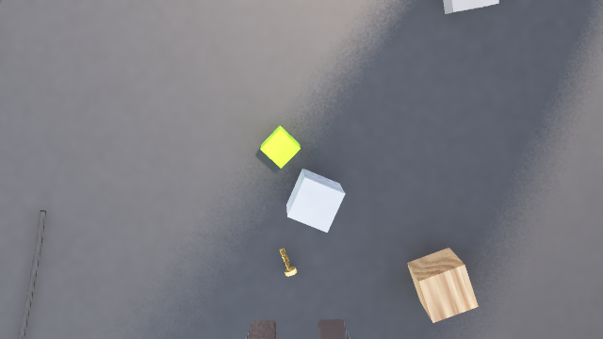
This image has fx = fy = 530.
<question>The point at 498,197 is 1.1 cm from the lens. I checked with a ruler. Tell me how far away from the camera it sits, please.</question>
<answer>About 42.3 cm, going by the photo. Is 1.1 cm a typo?</answer>
